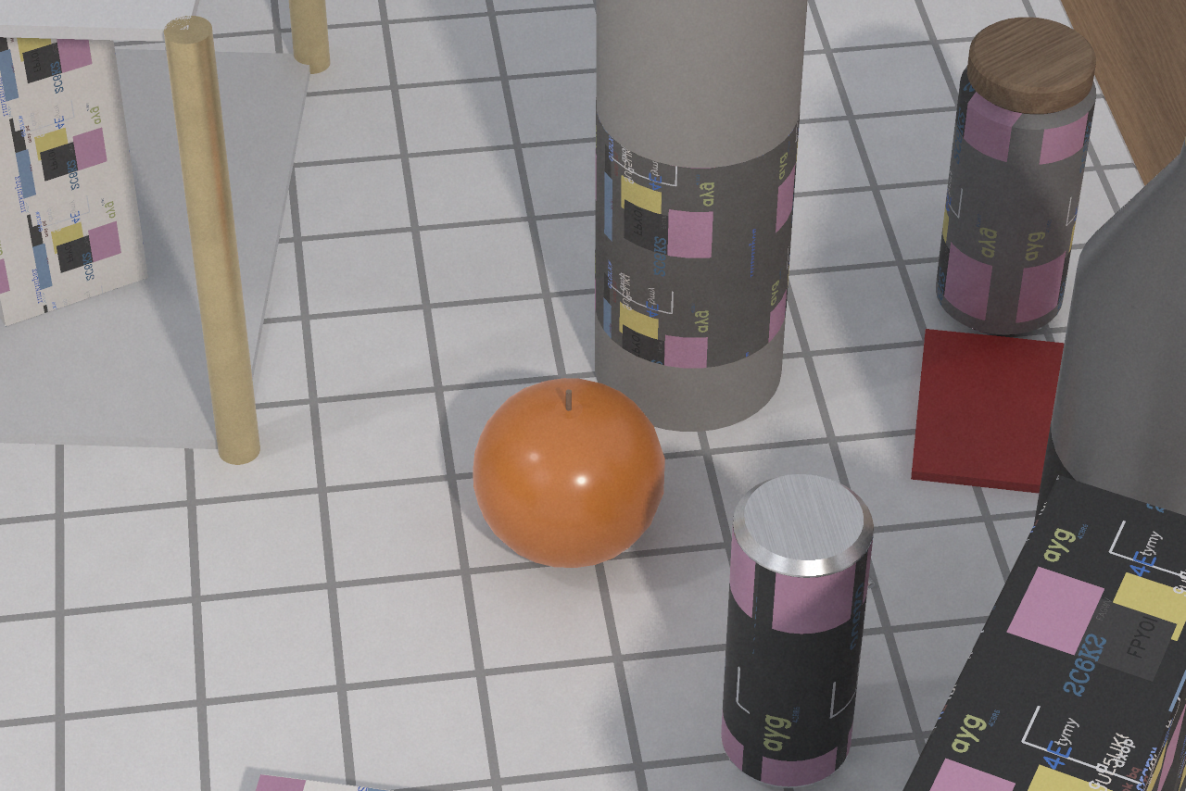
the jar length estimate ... 15.3 cm
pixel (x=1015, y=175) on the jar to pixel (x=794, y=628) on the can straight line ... 29.2 cm
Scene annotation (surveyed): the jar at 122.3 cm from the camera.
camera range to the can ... 103 cm
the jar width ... 6 cm
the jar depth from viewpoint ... 122.3 cm
